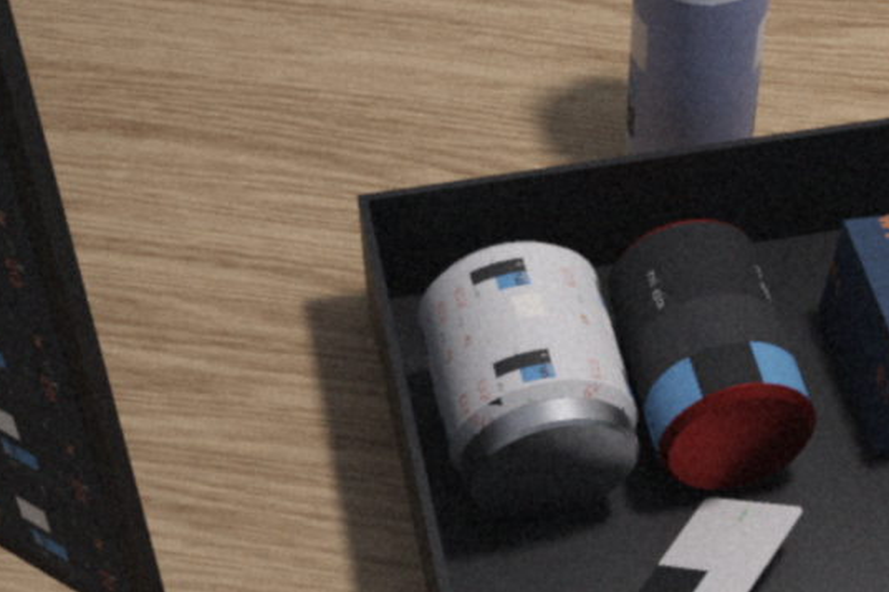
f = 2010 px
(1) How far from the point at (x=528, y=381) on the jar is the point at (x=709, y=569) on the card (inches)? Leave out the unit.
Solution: 4.6
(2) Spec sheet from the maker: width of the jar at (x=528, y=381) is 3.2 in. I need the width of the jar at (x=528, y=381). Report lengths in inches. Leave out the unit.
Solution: 3.2
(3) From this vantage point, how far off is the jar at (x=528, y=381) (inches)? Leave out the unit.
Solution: 33.3
